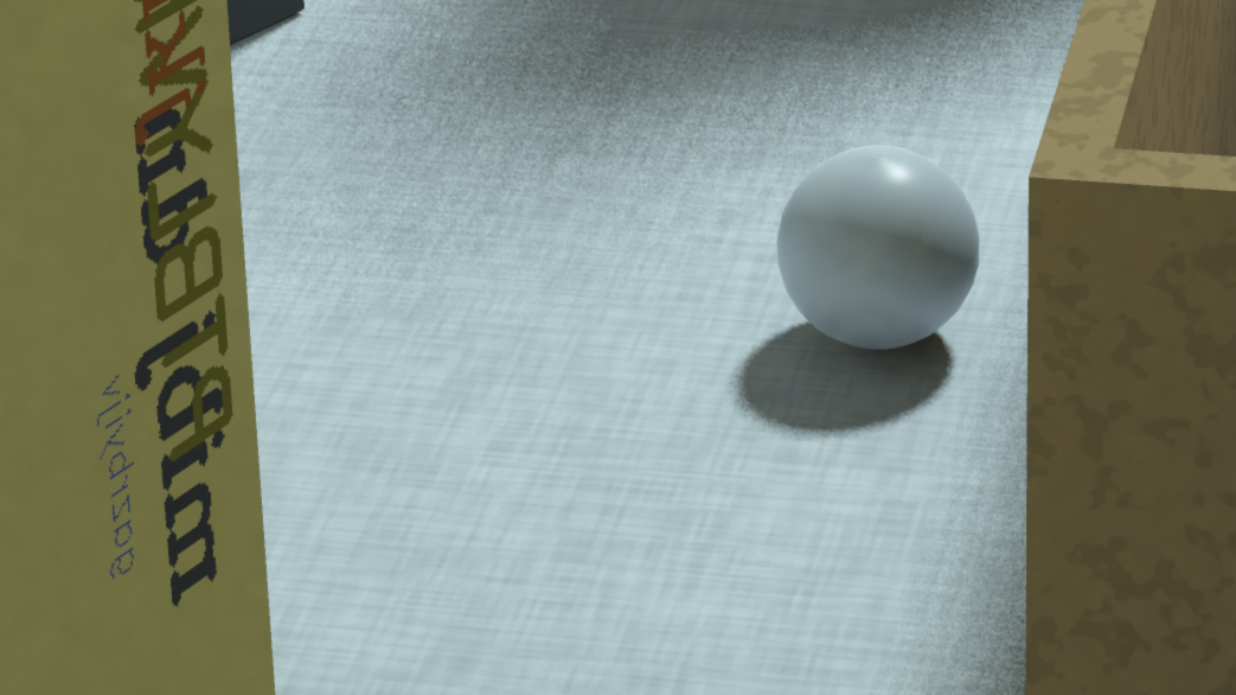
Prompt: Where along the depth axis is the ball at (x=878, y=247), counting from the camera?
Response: About 663 millimetres.

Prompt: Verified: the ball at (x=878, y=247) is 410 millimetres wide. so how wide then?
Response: 410 millimetres can't be right. It looks like about 25 millimetres.

